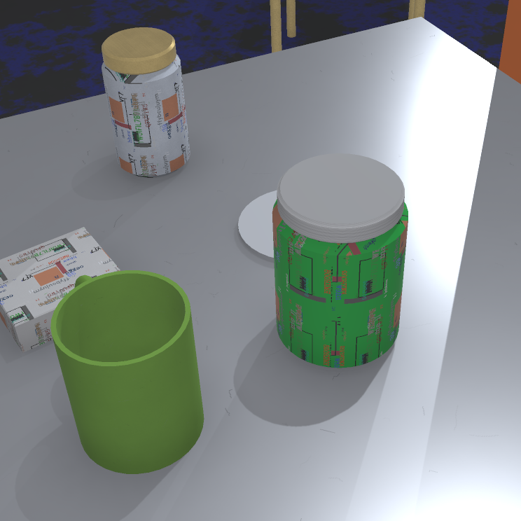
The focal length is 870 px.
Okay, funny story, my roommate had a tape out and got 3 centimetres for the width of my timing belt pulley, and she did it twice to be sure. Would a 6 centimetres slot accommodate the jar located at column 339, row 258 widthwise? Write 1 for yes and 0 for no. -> 0
